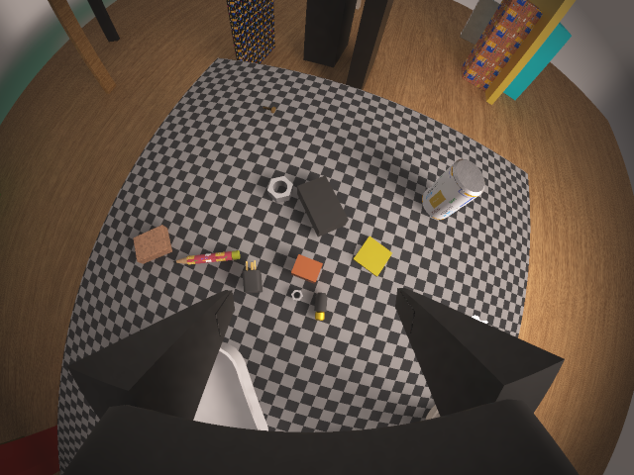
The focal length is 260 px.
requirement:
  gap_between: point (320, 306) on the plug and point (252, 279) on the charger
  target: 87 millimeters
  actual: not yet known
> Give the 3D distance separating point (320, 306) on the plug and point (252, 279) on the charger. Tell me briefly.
Somewhere around 110 millimeters.
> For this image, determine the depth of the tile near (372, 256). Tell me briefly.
Estimated at 420 millimeters.
